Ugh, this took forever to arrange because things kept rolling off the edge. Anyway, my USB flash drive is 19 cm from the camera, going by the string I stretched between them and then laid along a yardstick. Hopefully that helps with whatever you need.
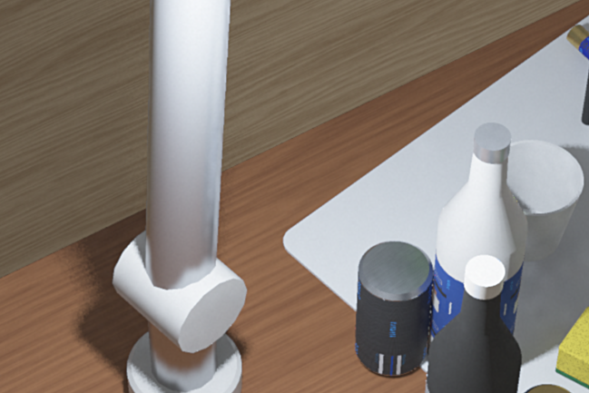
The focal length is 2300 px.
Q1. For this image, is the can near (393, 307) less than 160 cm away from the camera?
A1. No

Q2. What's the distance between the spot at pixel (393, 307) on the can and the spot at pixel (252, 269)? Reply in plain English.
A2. Straight-line distance, the spot at pixel (393, 307) on the can to the spot at pixel (252, 269): 21 cm.

